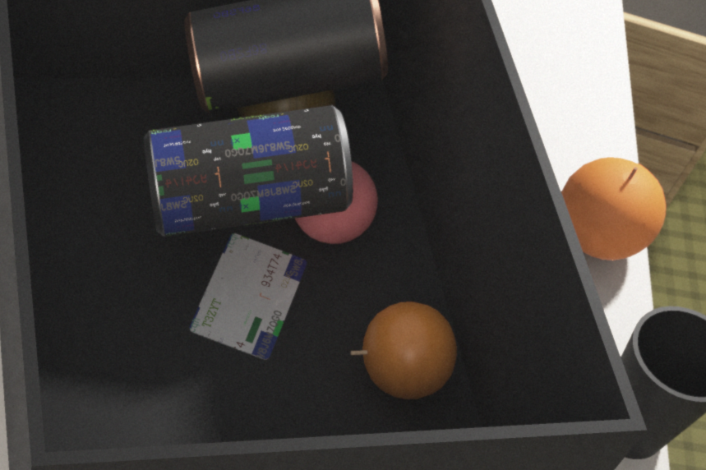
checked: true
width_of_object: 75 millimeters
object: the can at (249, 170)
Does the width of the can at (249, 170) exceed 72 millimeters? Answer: Yes
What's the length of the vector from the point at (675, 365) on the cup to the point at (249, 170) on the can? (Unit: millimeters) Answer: 340 millimeters
